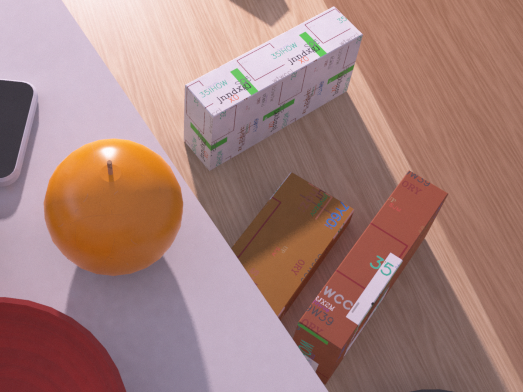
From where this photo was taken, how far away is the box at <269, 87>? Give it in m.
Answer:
Roughly 0.752 m.
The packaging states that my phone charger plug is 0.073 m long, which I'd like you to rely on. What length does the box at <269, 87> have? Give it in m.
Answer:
Roughly 0.191 m.
